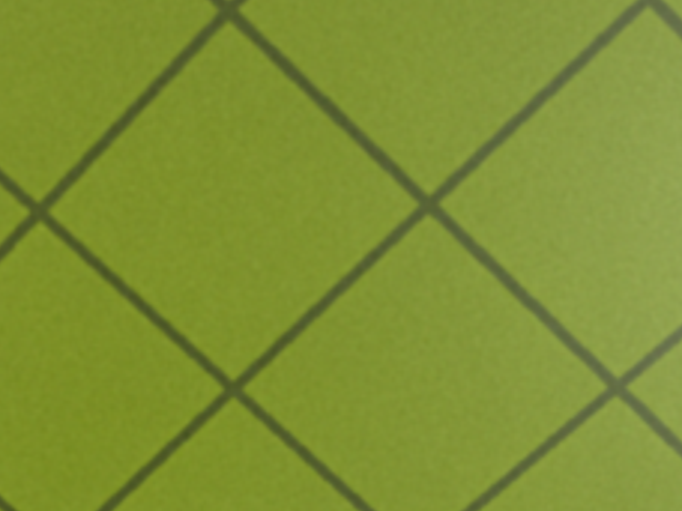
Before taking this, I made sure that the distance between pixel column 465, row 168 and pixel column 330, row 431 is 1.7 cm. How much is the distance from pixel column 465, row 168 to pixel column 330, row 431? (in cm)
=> It comes to 1.7 cm.
